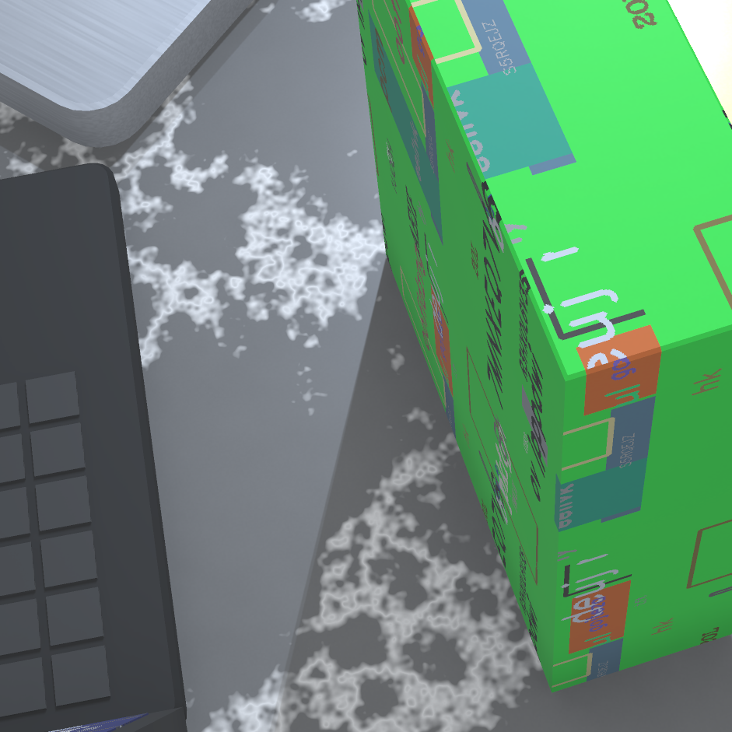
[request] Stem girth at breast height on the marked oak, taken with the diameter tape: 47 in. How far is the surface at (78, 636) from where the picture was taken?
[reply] Close to 21.9 in.
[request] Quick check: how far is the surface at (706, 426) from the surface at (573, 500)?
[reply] I get 1.4 in.
